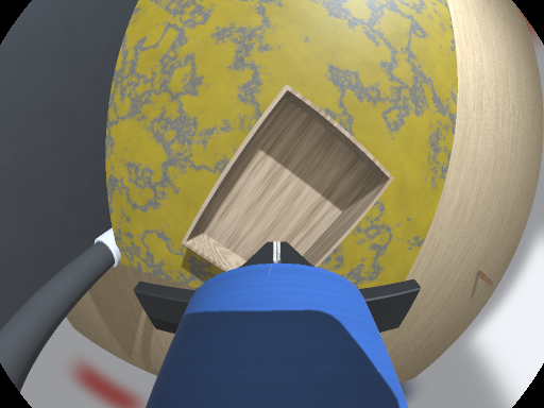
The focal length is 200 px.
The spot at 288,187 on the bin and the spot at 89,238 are 56.1 cm apart.
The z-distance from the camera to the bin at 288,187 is 31.4 cm.
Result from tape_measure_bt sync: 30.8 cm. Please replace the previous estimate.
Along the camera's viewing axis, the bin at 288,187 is 30.8 cm out.
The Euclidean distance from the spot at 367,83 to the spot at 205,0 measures 32.6 cm.
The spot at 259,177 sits 30.4 cm from the camera.
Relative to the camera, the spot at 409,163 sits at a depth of 29 cm.
